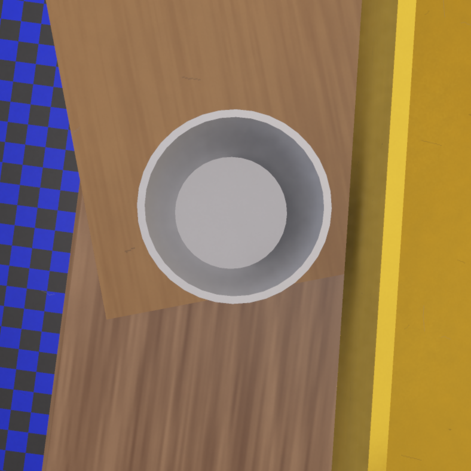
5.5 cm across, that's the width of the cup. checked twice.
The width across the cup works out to 5.5 cm.
